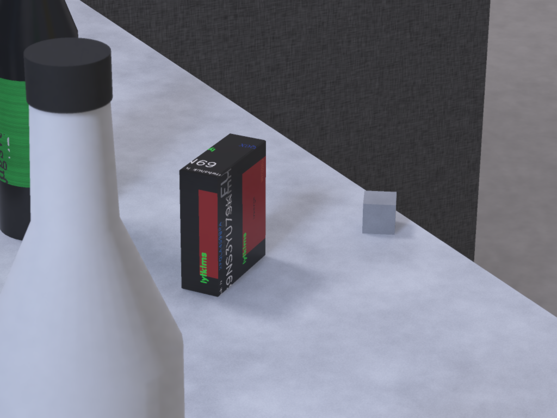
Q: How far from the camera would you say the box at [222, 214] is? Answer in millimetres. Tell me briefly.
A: 1041 mm from the camera.
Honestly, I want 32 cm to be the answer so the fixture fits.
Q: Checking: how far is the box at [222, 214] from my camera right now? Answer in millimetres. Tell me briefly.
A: Estimated at 1041 mm.
